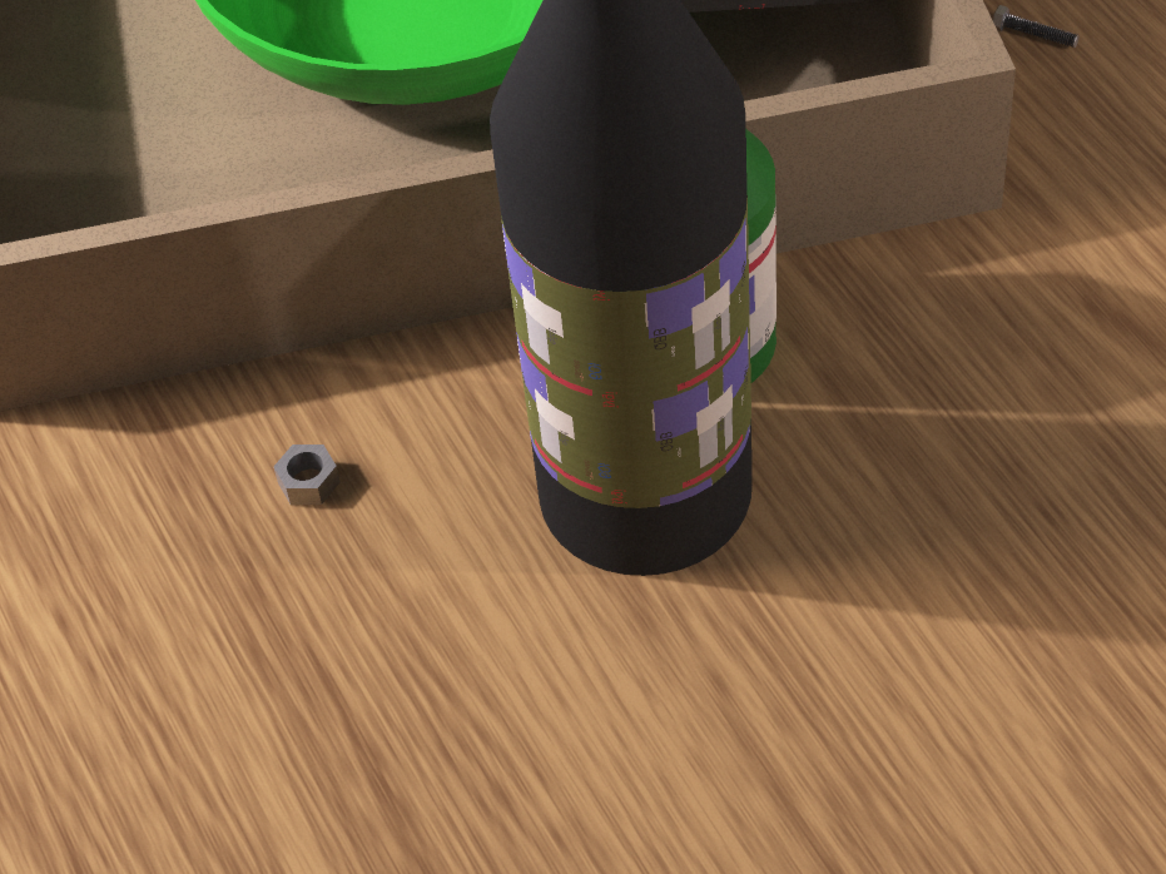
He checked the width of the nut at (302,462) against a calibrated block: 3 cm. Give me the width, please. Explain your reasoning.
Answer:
Real span = 3.0 cm (given)
There's nothing to calculate: the width is 3.0 cm.
